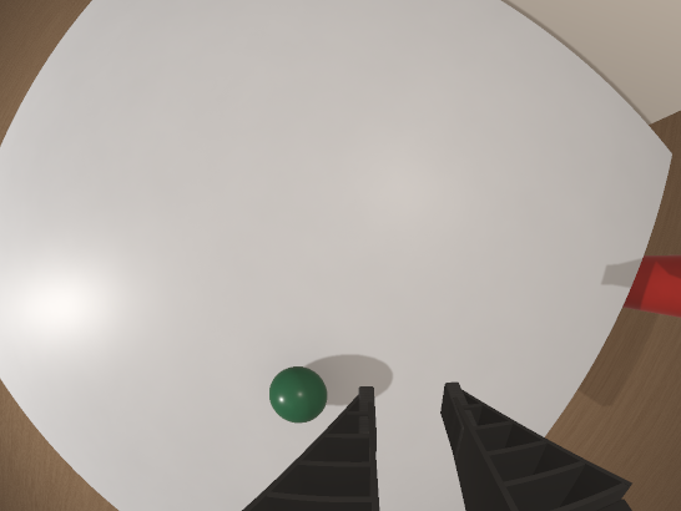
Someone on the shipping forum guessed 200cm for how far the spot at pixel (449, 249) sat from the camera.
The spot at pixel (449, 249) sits 24.3cm from the camera.
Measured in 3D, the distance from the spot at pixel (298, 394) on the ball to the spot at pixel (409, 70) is 26.6cm.
